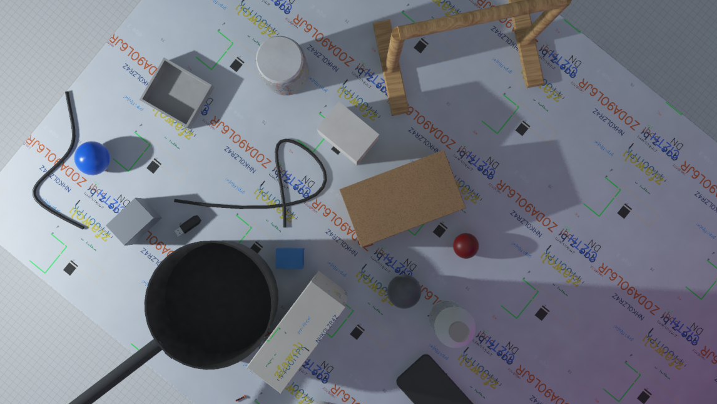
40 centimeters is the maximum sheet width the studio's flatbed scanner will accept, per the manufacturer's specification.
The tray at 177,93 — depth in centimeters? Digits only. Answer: 137.5
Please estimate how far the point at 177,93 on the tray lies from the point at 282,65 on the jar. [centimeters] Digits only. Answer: 22.6
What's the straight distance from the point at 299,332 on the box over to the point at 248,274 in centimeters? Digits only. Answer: 24.5
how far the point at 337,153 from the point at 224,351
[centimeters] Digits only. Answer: 38.6
